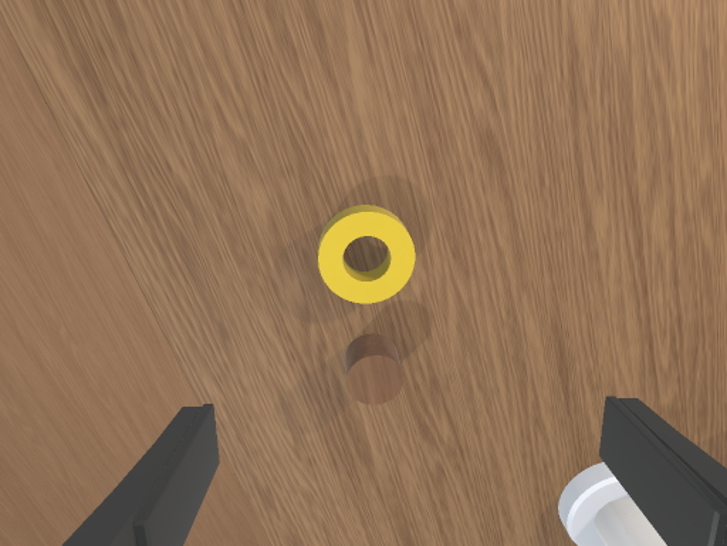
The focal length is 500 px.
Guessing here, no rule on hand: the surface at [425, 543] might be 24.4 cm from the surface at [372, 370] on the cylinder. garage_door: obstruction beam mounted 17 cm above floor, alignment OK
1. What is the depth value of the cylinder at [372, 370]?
about 34.3 cm
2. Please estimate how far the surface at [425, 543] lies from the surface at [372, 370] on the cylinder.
about 21.3 cm
